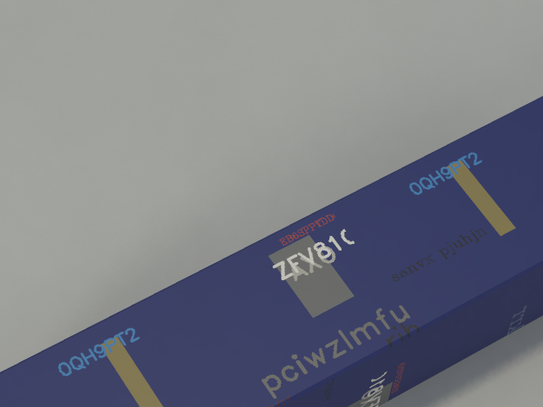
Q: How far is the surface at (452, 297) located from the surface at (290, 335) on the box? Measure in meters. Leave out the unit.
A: 0.043
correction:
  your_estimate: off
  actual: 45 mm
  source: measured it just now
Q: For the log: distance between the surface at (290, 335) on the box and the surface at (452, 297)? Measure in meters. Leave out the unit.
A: 0.045
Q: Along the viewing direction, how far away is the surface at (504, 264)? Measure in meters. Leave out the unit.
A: 0.514
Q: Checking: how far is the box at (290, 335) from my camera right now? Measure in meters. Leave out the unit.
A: 0.498
